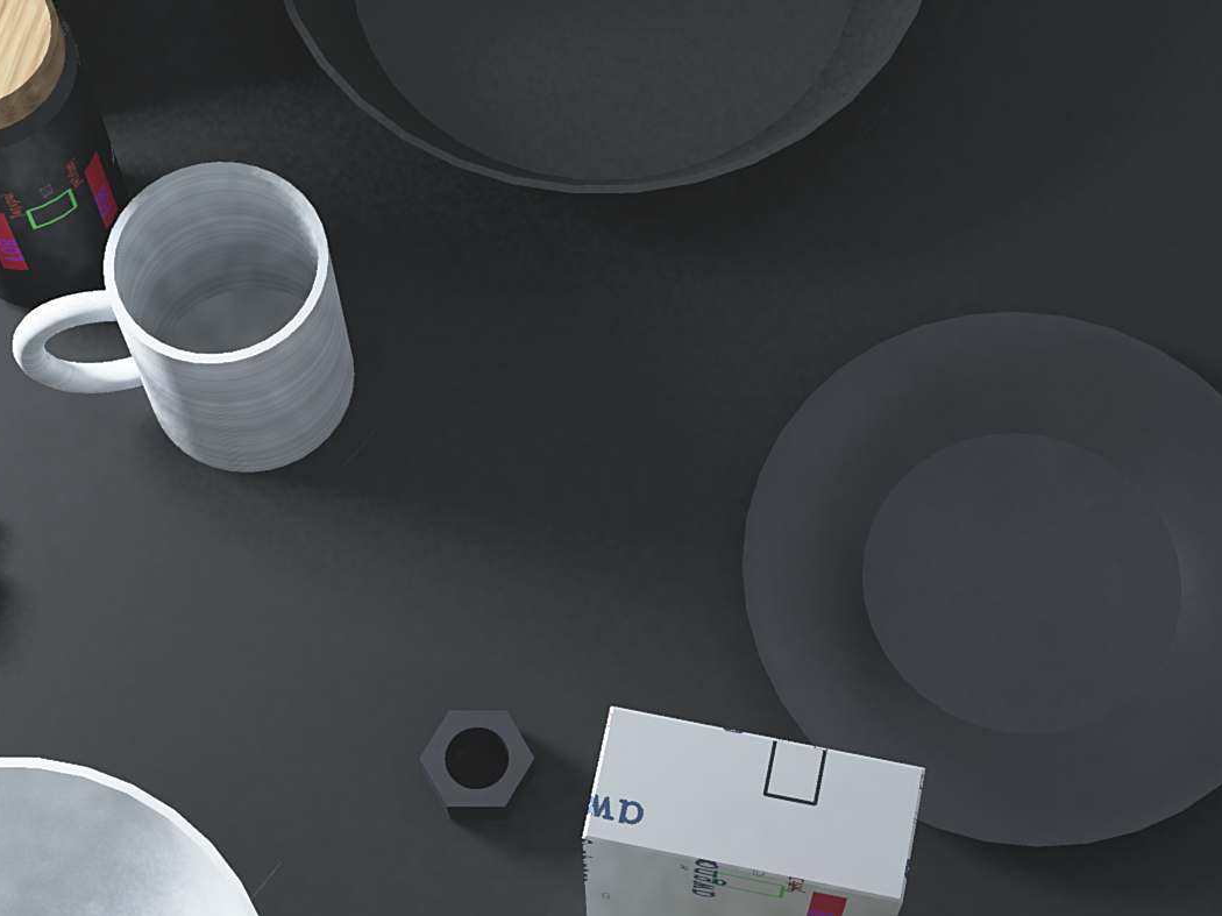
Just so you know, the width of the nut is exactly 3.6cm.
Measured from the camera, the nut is 89.2cm away.
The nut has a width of 3.6cm.
